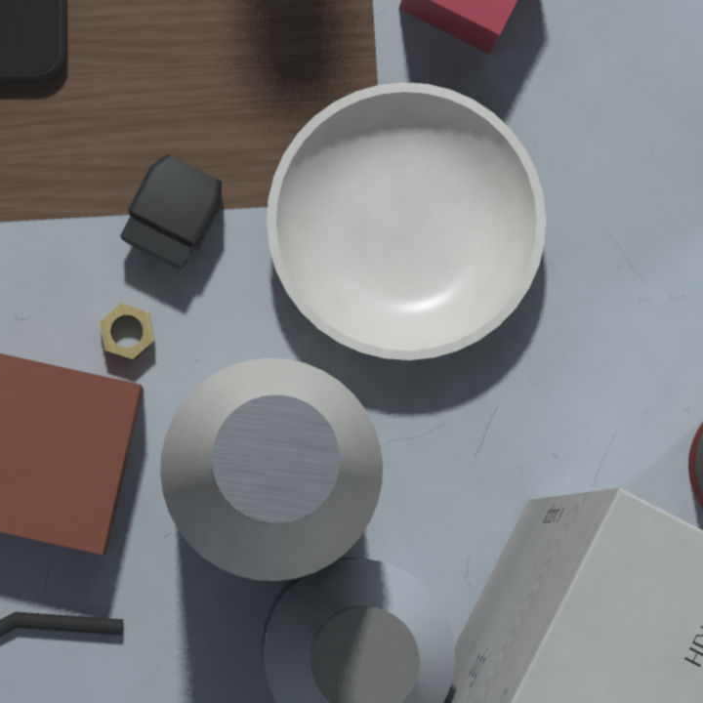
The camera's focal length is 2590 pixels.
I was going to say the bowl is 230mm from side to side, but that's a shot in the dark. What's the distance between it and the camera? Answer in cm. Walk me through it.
Actual size ≈ 8.8 cm
Endpoints: (308, 123), (504, 319)
Apparent size = √((504 - 308)² + (319 - 123)²) = 277 px
Distance from the camera = focal length · actual size / apparent size = 2590 · 8.8 / 277 = 82.3 cm
